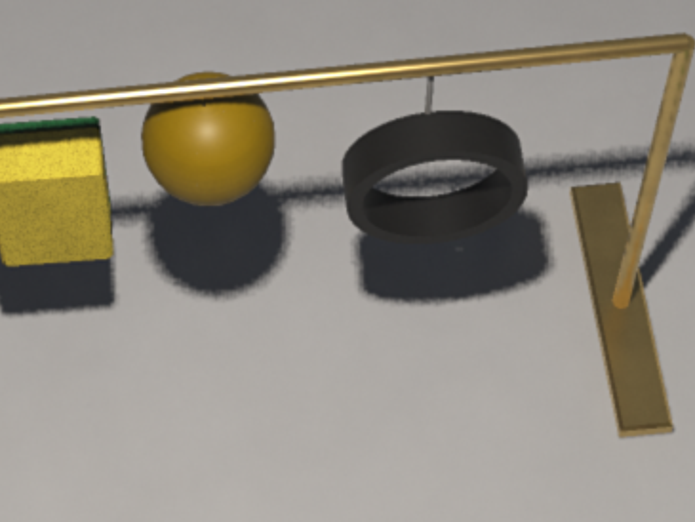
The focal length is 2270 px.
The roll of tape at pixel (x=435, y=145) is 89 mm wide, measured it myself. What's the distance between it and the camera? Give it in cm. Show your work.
Physical size = 8.9 cm (as stated)
Edge pixels: (345, 191), (522, 162)
Size in the image = √((522 − 345)² + (191 − 162)²) = 179 px
Depth = focal length × physical size / size in the image = 2270 × 8.9 / 179 = 112.9 cm
